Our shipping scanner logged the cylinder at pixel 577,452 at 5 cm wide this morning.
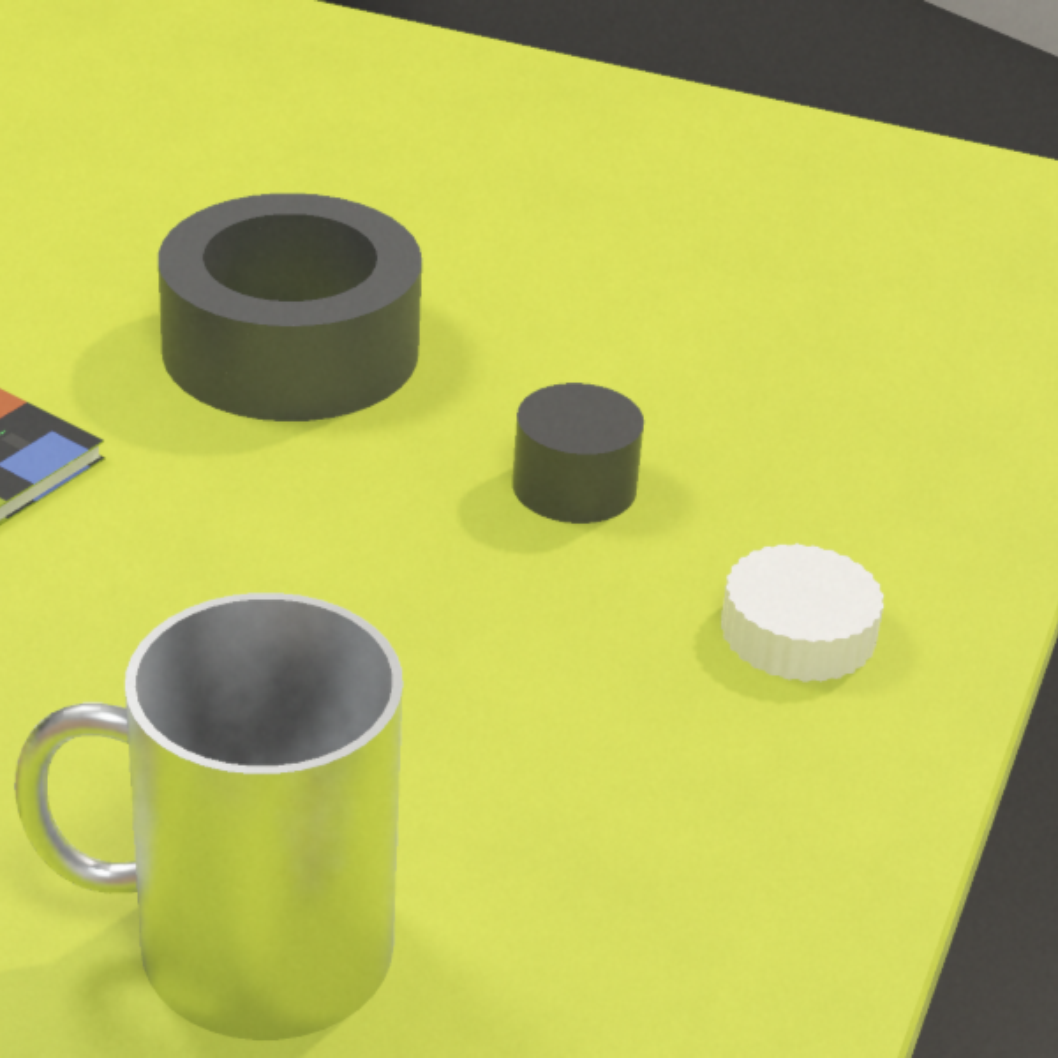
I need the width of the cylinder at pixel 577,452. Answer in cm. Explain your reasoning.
Physical size: about 5.0 cm (your figure)
No estimate is needed, so the answer is 5.0 cm.
